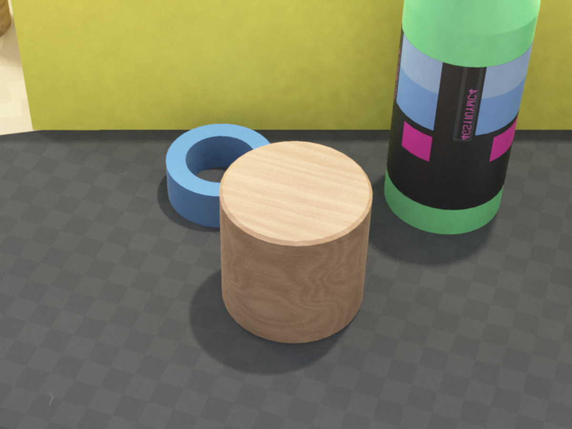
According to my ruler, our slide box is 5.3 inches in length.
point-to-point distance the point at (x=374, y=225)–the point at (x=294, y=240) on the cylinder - 3.9 inches
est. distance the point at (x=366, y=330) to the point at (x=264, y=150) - 3.3 inches
